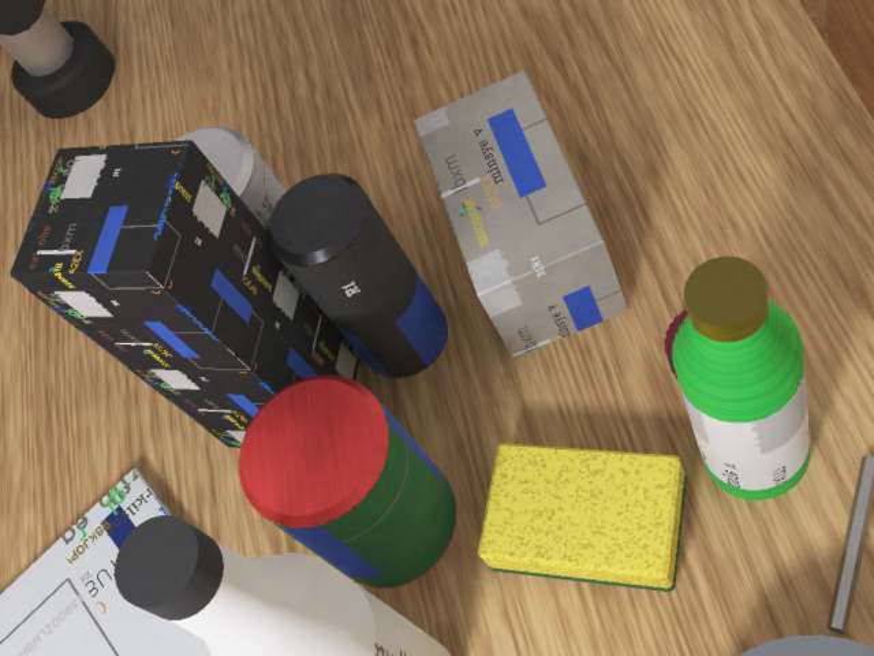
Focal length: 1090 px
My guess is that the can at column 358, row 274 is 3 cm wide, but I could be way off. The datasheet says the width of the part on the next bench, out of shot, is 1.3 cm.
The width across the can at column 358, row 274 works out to 5 cm.
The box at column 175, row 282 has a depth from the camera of 46 cm.
